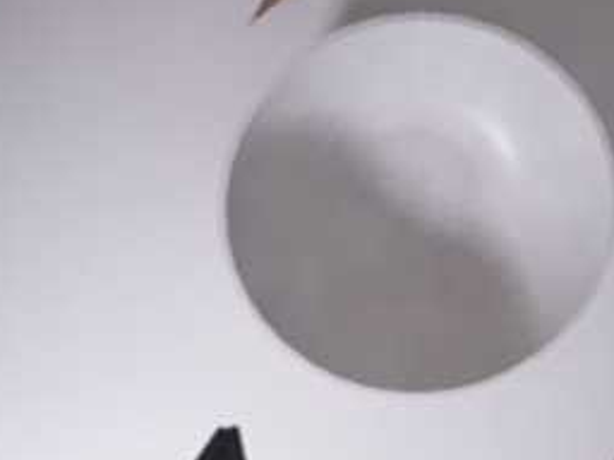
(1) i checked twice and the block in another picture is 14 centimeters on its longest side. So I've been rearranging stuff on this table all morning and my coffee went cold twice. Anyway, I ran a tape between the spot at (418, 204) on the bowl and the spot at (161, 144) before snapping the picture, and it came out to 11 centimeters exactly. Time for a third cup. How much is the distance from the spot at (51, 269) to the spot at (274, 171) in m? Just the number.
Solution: 0.131
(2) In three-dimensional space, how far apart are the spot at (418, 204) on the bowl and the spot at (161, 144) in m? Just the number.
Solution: 0.11
